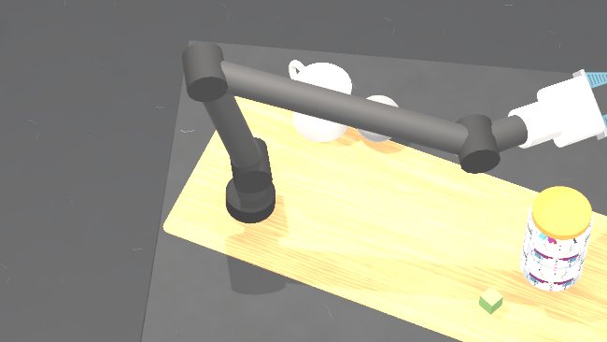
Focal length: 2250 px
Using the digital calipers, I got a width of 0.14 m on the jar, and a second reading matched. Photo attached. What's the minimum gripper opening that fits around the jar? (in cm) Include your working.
Real size ≈ 14.0 cm (from the question)
No estimate is needed, so the answer is 14.0 cm.
